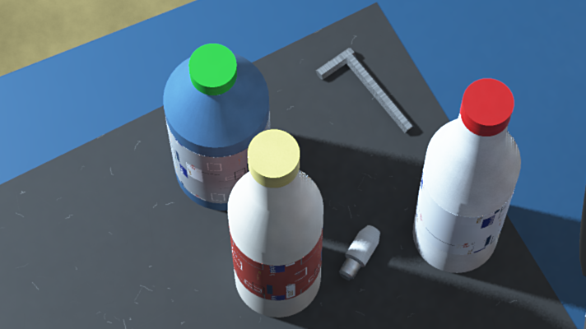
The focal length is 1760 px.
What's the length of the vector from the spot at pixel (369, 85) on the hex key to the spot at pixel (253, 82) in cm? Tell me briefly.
15.9 centimetres
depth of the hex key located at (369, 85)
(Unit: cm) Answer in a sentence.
That's 127.6 centimetres.
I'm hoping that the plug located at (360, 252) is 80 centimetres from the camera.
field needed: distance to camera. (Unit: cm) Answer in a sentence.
The depth is 122.1 centimetres.
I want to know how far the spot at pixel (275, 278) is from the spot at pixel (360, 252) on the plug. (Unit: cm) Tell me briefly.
approx 10.2 centimetres
